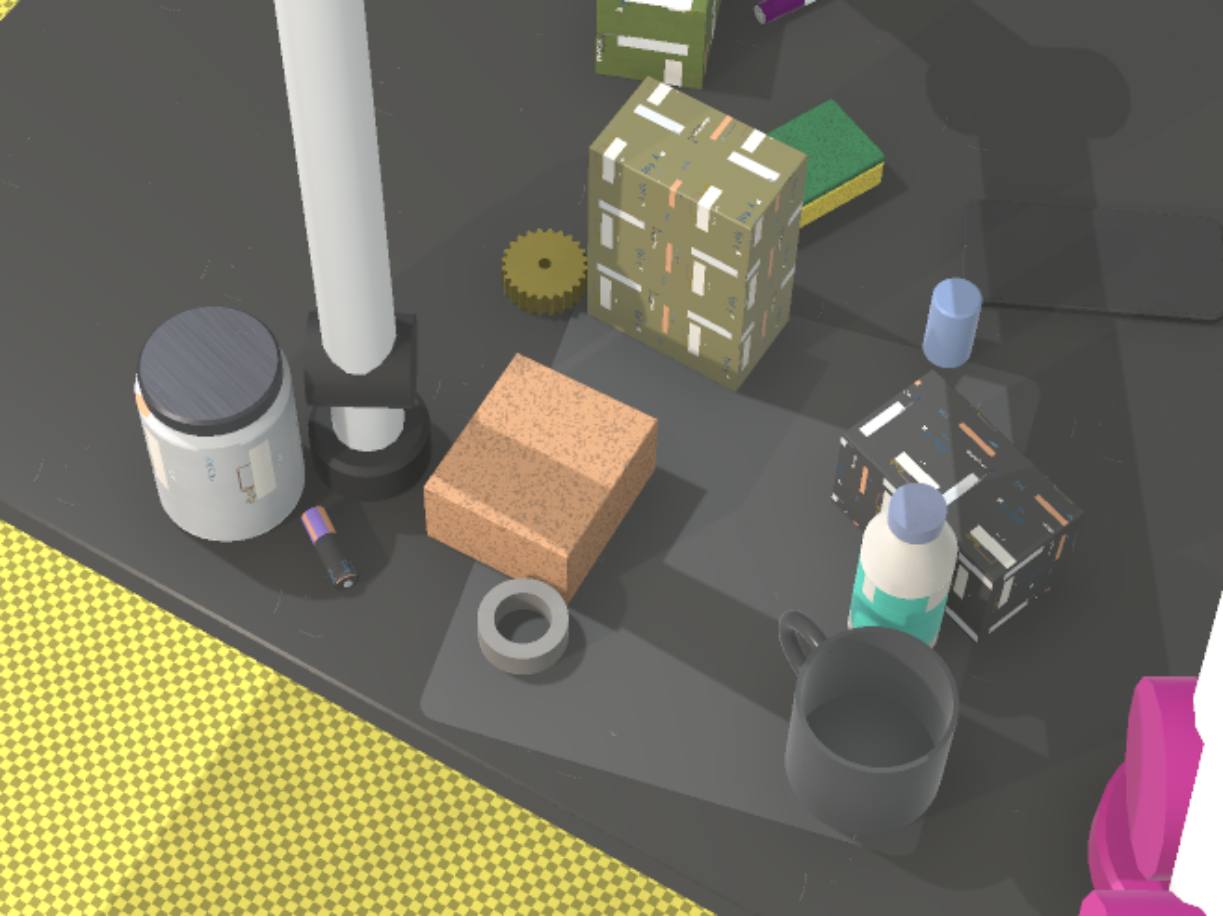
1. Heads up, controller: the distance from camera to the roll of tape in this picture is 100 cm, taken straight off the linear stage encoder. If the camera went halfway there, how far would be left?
50 cm
